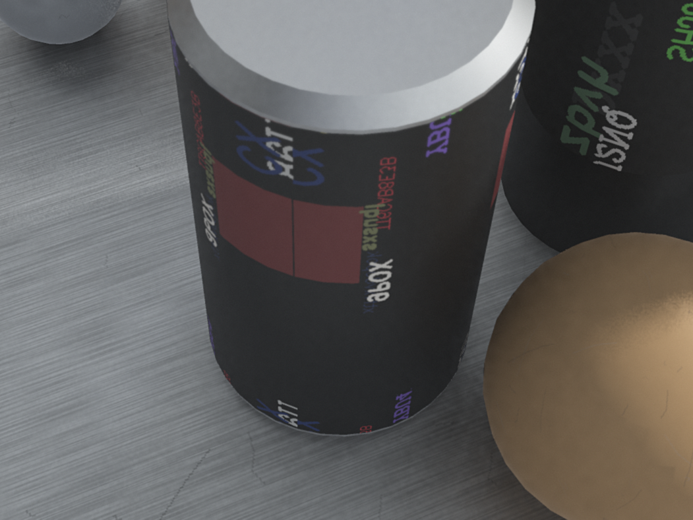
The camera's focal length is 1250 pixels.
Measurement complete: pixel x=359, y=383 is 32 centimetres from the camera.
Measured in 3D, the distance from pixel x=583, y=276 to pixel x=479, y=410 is 7.2 centimetres.
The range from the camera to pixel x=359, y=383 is 32 centimetres.
